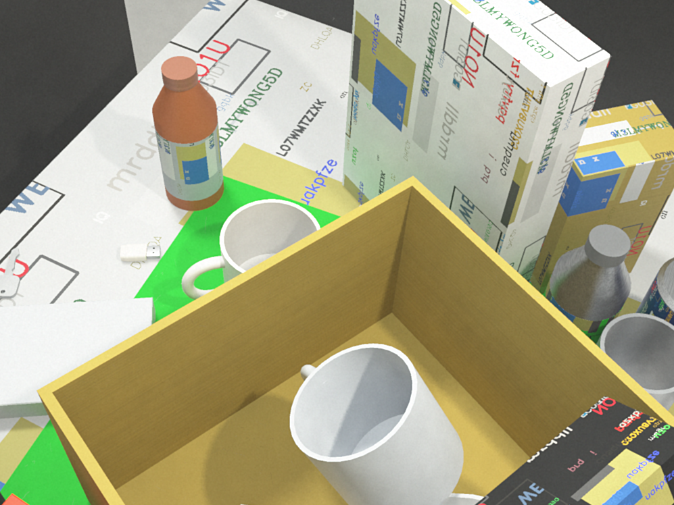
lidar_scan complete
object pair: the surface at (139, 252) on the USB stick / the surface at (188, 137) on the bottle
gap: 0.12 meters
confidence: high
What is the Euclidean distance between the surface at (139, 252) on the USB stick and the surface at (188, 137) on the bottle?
0.12 meters.
